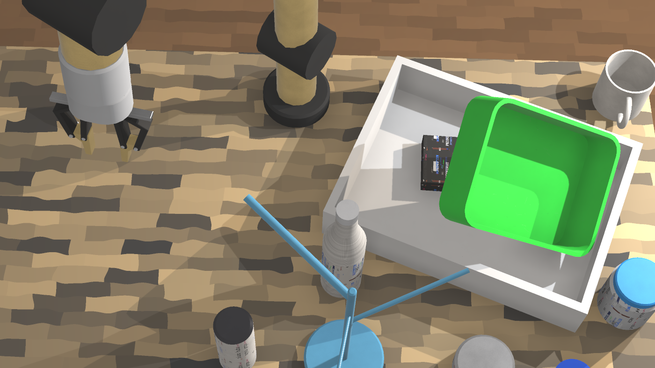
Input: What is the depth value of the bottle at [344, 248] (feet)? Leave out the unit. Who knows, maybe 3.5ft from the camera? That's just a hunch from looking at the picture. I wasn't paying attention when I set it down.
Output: 4.6
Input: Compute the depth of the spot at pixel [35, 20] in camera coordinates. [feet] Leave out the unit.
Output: 9.2
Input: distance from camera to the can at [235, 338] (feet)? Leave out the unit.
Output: 4.5
